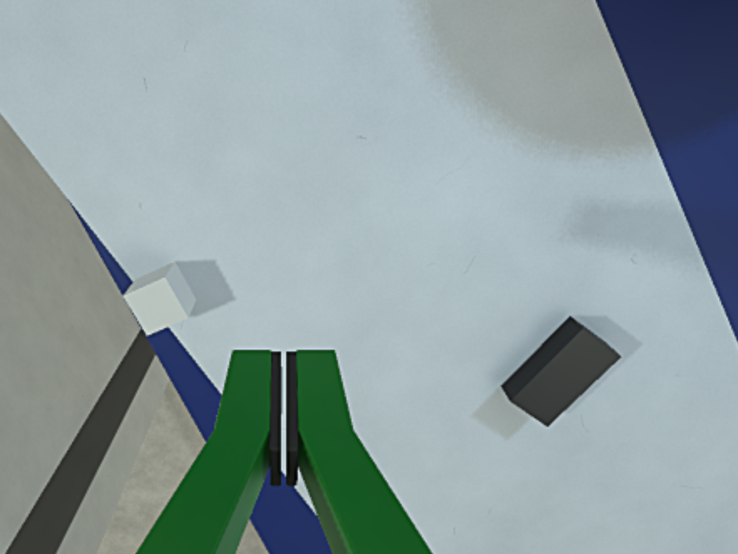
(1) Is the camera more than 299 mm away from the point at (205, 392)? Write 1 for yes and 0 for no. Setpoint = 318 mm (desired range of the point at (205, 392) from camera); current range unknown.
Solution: 0
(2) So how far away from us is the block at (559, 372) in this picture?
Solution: 259 mm
